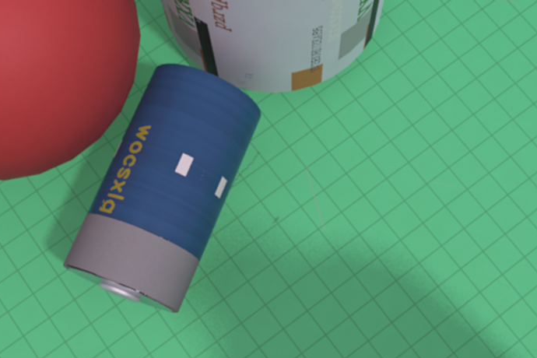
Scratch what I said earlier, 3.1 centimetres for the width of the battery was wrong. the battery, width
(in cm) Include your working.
Depth ≈ 21.9 cm
Opposite edges: (112, 160), (220, 211)
Size in the image = √((220 - 112)² + (211 - 160)²) = 119 px
Focal length ≈ 810 px
Real size = depth × size in the image / focal length = 21.9 × 119 / 810 = 3.2 cm
